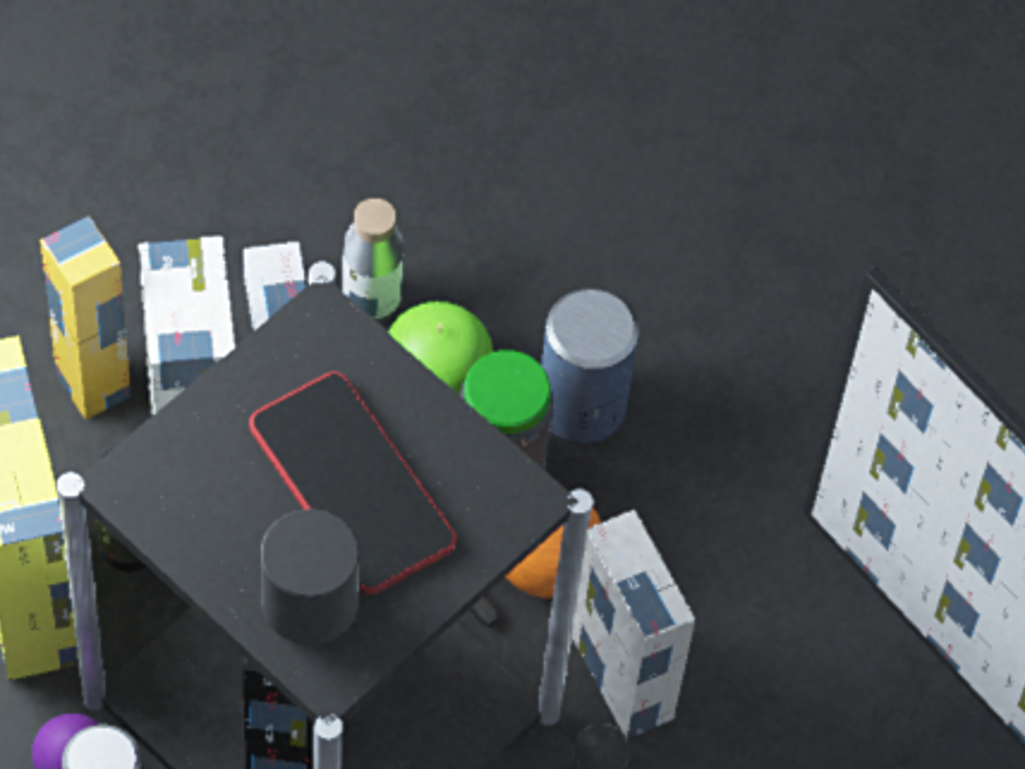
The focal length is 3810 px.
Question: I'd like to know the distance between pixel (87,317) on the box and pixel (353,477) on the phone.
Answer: 0.36 m

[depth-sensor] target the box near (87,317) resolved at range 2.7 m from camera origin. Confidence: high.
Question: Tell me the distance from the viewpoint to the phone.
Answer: 2.42 m

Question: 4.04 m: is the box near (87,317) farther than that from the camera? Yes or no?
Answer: no

